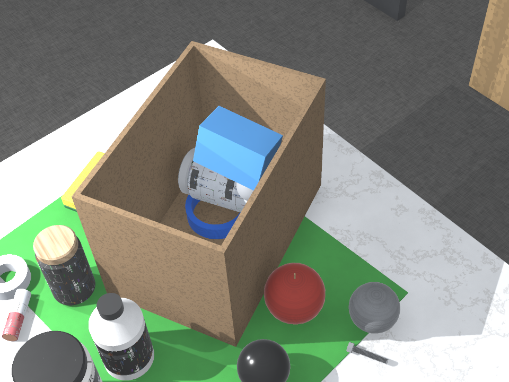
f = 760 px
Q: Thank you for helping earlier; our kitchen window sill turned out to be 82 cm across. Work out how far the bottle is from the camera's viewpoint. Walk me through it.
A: Real size: about 6.4 cm
Endpoints: (96, 346), (146, 325)
Size in pixels = sqrt((146 - 96)^2 + (346 - 325)^2) = 54 px
Depth = focal length * real size / size in pixels = 760 * 6.4 / 54 = 90.1 cm
